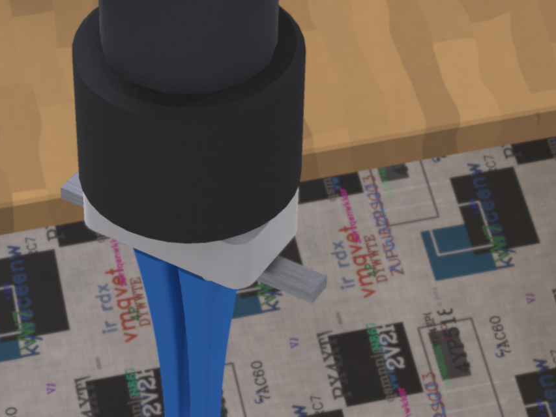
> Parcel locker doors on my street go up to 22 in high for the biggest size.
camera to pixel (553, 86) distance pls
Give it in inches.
~47.3 in
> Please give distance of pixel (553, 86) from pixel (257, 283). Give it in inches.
~40.4 in
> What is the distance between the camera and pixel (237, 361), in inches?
~84.5 in
